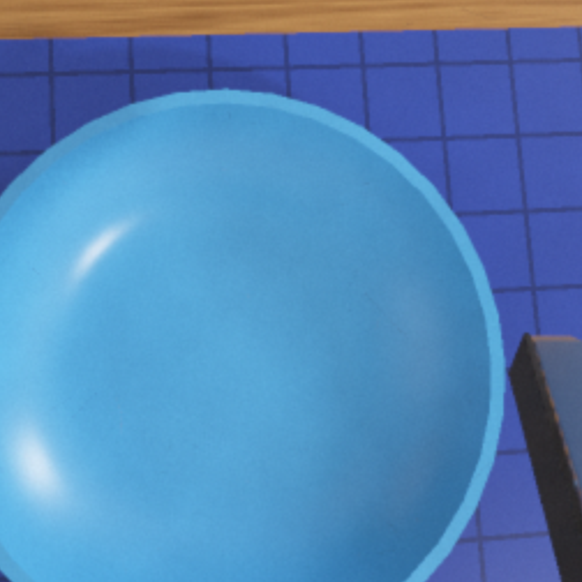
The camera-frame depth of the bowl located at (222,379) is 8.1 inches.
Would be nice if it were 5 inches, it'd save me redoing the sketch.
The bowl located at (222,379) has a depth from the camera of 8.1 inches.
